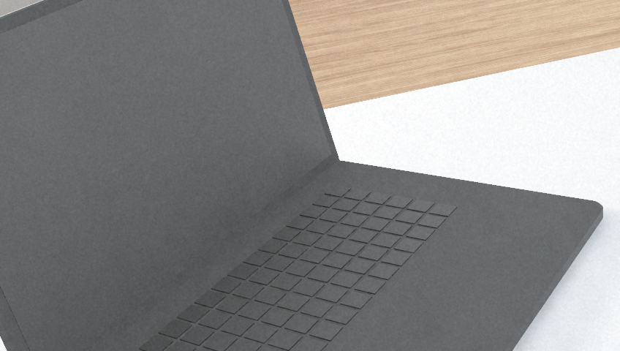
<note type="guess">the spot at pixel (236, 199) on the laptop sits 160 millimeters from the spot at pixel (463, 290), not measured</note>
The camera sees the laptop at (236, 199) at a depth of 729 millimeters.
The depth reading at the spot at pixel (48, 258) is 590 millimeters.
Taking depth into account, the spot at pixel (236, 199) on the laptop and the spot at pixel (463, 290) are 195 millimeters apart.
